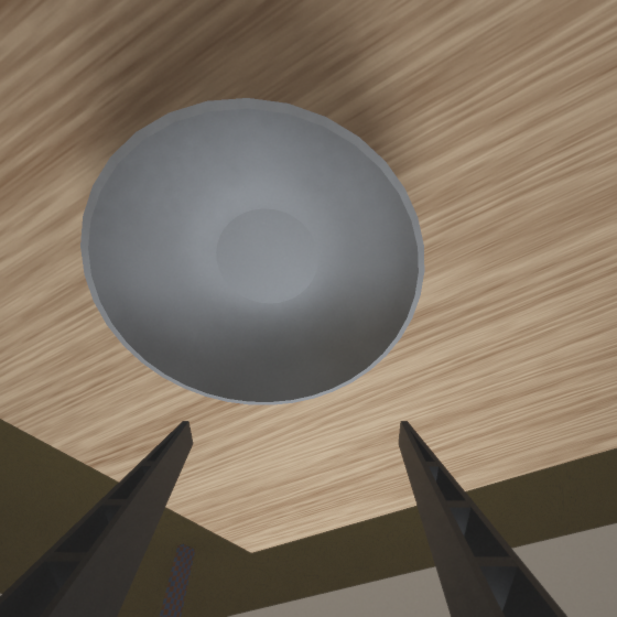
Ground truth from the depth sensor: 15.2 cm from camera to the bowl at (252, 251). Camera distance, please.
15.2 cm

